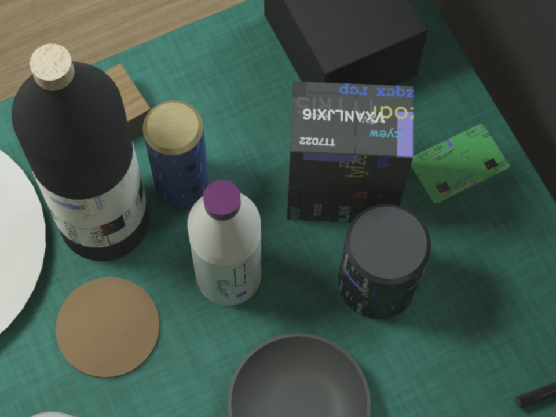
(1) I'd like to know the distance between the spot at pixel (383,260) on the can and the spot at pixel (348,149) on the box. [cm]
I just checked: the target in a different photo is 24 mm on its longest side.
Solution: 10
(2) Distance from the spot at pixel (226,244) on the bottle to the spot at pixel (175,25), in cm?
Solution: 135.8
